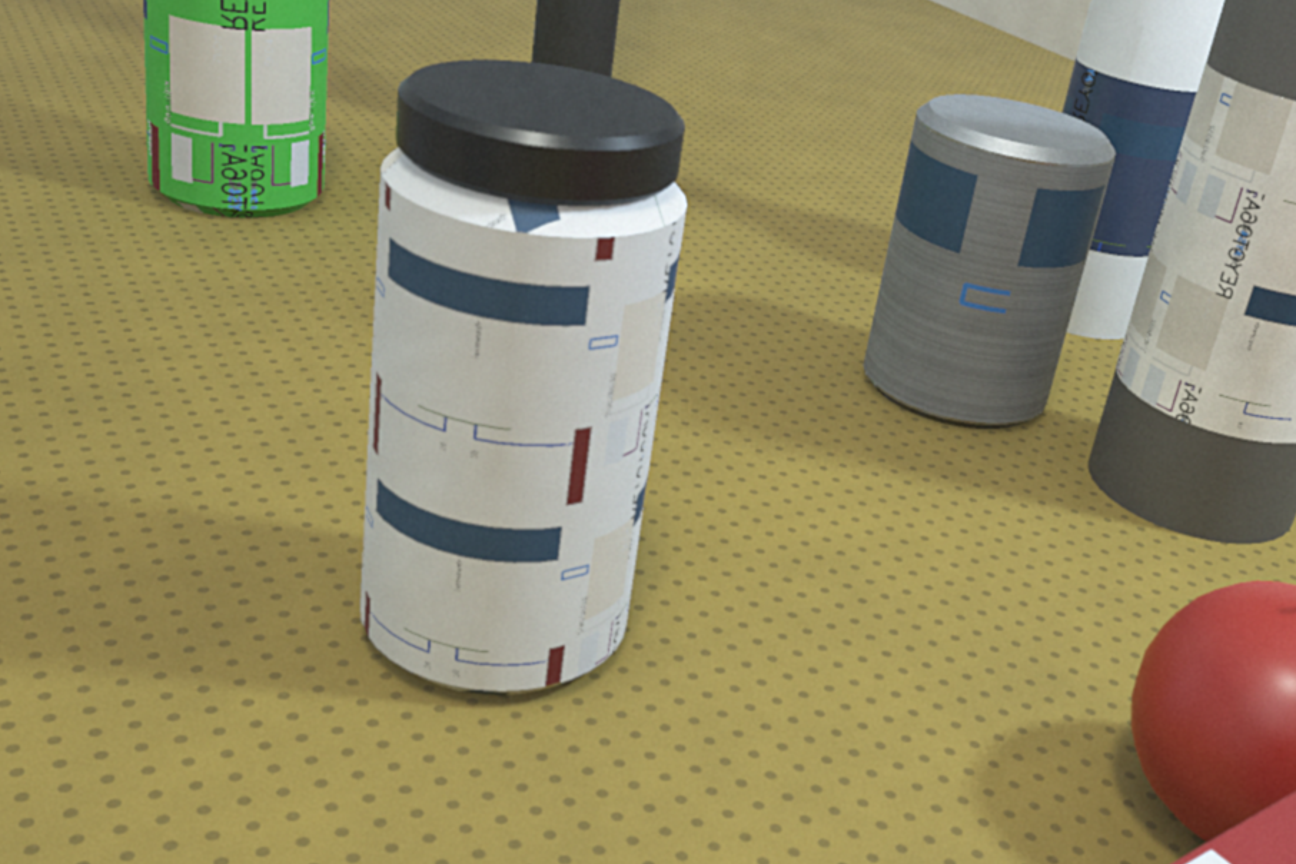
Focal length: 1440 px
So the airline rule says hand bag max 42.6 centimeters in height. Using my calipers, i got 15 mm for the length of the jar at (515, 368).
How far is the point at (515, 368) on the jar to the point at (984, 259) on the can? 24.1 centimeters.
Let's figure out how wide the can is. 7.1 centimeters.
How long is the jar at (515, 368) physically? I think there's been a mix-up: it looks like 15 centimeters, not 15 mm.
